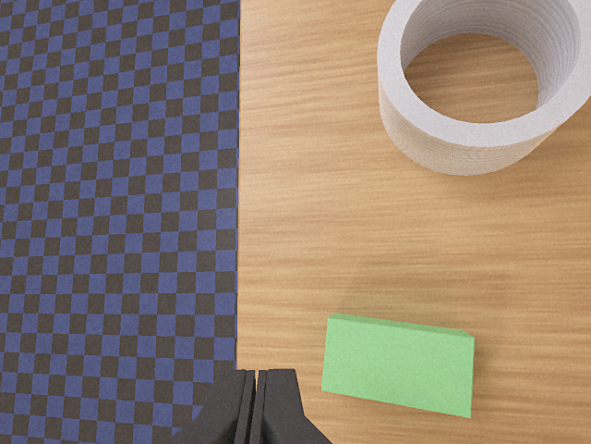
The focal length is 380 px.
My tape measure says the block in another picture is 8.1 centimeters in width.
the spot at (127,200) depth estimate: 116.3 centimeters.
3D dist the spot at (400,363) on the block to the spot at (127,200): 114.1 centimeters.
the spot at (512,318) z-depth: 19.8 centimeters.
